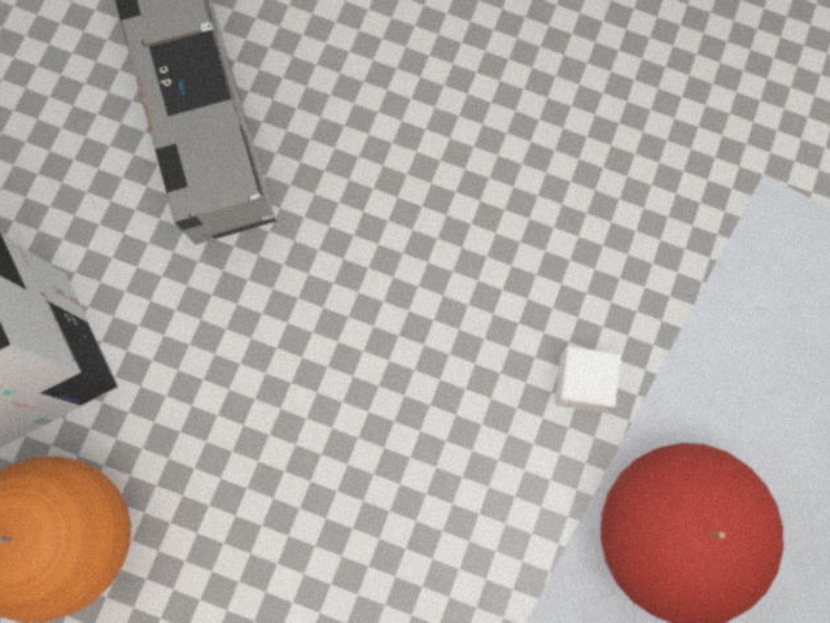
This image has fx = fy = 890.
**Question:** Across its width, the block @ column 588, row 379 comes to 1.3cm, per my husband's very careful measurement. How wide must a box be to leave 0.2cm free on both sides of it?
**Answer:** 1.7cm

